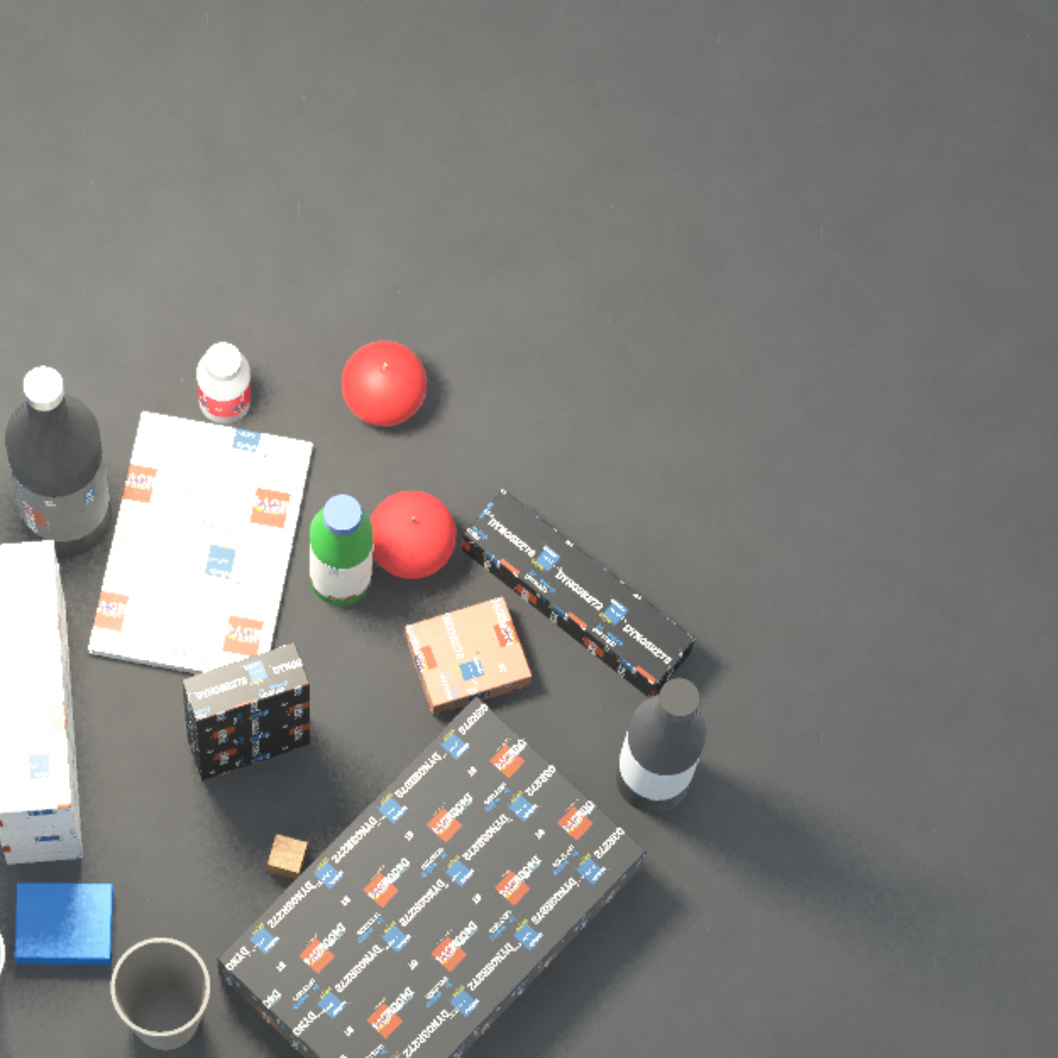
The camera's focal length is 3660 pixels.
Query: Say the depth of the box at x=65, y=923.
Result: 9.7ft
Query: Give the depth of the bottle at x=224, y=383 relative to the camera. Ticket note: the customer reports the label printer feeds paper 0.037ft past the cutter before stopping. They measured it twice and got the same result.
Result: 10ft
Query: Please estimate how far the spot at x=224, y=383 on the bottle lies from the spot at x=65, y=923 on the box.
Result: 1.5ft
